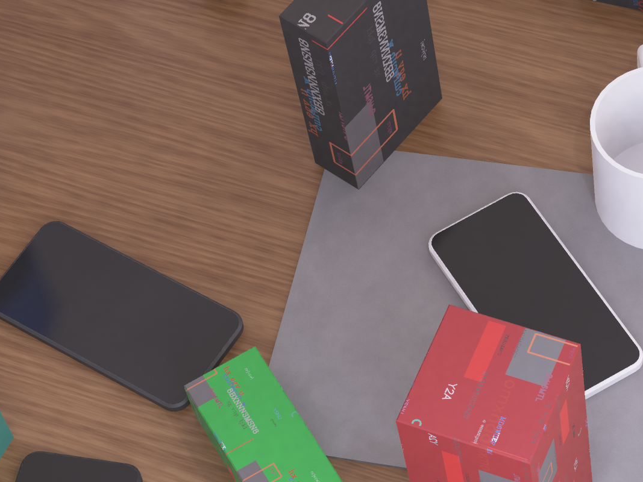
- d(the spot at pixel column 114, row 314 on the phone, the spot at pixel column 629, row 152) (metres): 0.35
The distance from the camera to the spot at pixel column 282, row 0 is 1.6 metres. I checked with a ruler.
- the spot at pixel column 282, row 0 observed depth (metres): 1.6
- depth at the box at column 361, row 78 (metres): 1.43
